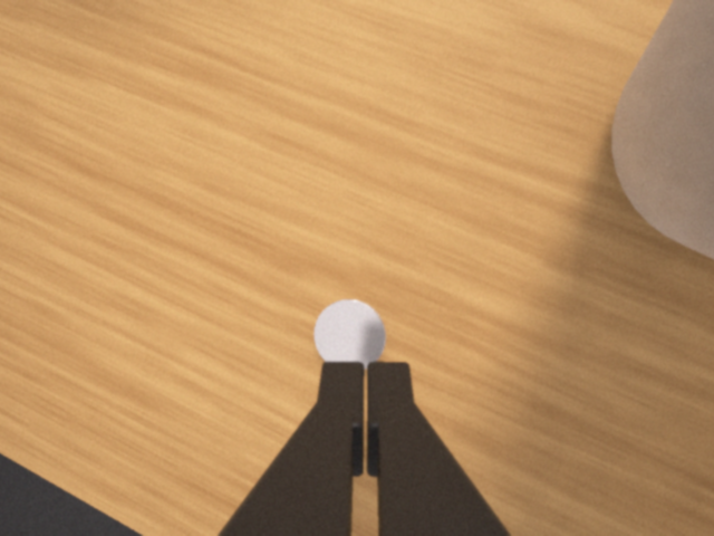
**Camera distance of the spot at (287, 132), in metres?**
0.155 metres

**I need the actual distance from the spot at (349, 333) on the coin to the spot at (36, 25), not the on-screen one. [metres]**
0.145 metres

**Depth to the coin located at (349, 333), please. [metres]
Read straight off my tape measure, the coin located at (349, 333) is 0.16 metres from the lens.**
0.16 metres

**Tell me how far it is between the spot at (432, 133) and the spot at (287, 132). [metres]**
0.045 metres

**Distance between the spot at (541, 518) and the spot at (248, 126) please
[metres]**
0.151 metres

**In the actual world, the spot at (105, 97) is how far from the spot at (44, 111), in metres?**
0.025 metres

